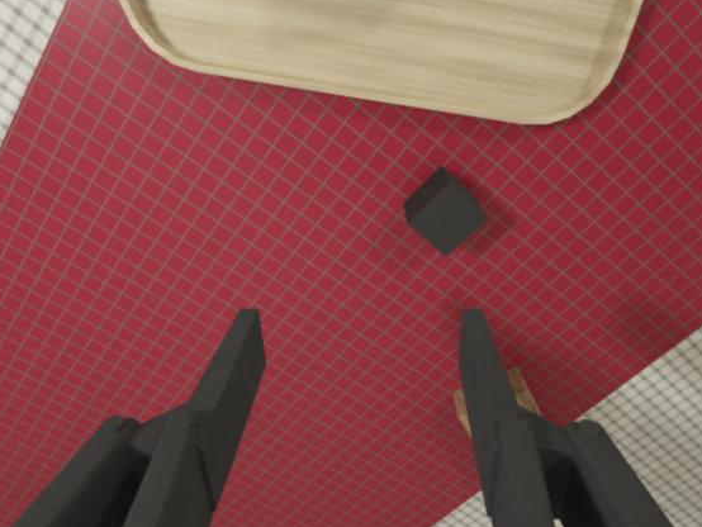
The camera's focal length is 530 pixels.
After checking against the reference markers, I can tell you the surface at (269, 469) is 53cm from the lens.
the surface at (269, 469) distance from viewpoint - 53cm
